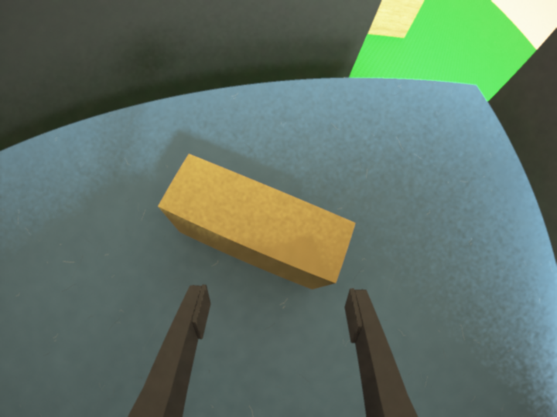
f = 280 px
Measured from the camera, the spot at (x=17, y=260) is 7.4 inches away.
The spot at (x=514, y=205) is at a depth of 10.8 inches.
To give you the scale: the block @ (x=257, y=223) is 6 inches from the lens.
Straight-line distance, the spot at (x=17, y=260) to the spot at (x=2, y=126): 24.8 inches.
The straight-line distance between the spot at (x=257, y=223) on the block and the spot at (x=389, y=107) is 8.4 inches.
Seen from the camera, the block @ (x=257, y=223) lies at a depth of 6 inches.
